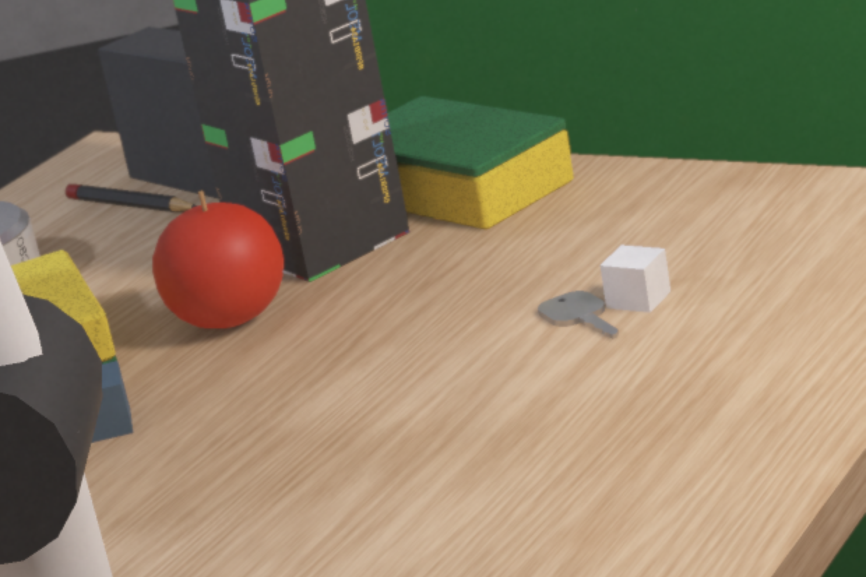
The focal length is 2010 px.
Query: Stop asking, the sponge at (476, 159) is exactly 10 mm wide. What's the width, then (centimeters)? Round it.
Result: I think there's been a mix-up: it looks like 10 centimetres, not 10 mm.
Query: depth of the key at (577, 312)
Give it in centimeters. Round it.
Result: About 94 centimetres
